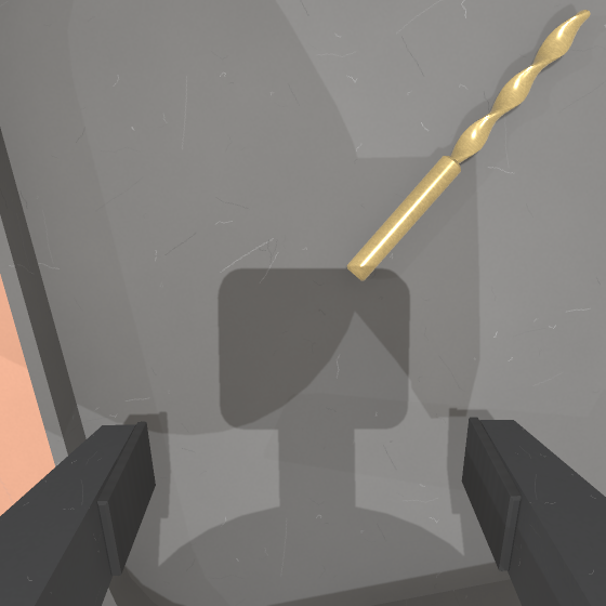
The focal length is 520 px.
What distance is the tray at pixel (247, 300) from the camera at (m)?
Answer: 0.124 m
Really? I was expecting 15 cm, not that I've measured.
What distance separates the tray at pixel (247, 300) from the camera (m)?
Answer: 0.124 m
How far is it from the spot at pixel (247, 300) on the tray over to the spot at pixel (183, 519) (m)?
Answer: 0.058 m
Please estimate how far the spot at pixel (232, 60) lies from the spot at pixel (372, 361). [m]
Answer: 0.076 m
